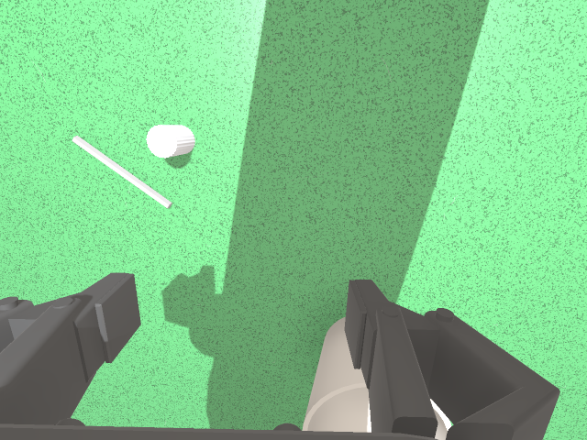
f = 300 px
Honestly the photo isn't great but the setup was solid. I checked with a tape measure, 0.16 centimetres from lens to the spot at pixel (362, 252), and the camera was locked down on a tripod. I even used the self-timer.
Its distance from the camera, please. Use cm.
It looks closer to 22.8 centimetres, so I'd double-check that 0.16 centimetres.
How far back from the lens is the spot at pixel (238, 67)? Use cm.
19.8 centimetres
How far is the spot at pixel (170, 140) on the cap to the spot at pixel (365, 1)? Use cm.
14.5 centimetres
